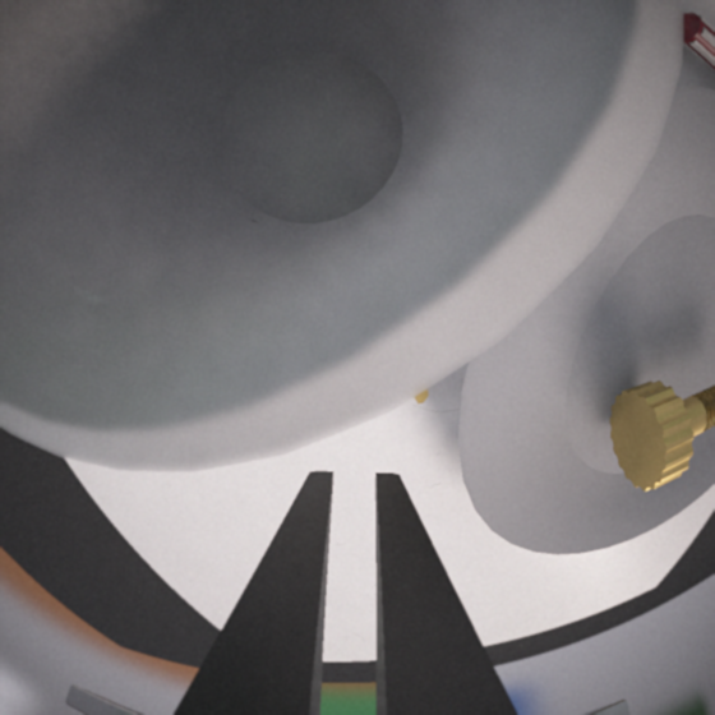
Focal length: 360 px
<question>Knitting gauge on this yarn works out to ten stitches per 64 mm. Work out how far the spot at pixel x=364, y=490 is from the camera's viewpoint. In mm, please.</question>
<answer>172 mm, roughly.</answer>
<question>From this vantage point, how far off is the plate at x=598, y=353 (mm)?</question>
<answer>About 132 mm.</answer>
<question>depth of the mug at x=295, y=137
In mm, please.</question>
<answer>Close to 98 mm.</answer>
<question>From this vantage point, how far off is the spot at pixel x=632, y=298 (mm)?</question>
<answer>120 mm from the camera.</answer>
